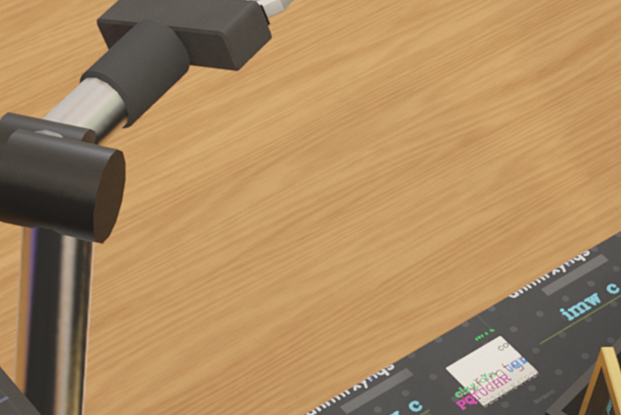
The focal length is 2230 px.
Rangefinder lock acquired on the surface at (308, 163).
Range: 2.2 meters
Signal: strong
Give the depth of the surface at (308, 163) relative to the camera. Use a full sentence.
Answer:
The surface at (308, 163) is at a depth of 2.2 meters.
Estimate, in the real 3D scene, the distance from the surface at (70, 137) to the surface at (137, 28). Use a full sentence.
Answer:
A straight line from the surface at (70, 137) to the surface at (137, 28) would be 0.09 meters long.
